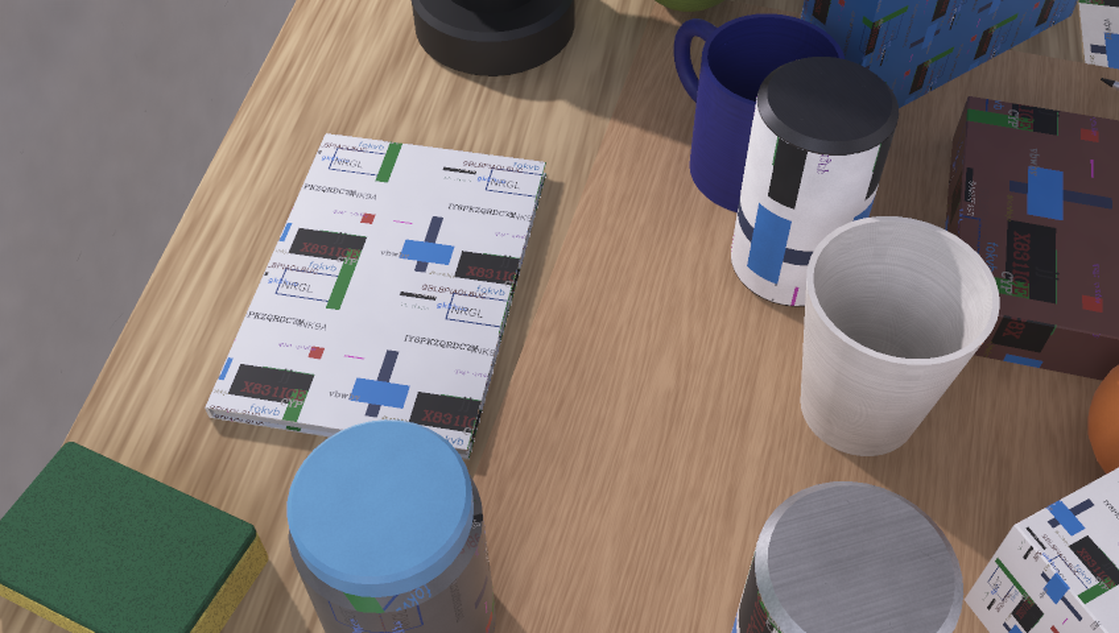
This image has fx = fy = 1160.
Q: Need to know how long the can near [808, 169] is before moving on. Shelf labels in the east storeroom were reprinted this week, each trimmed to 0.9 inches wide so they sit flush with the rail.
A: 5.1 inches
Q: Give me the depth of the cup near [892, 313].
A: 22.4 inches
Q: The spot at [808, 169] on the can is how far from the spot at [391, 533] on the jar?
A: 10.2 inches
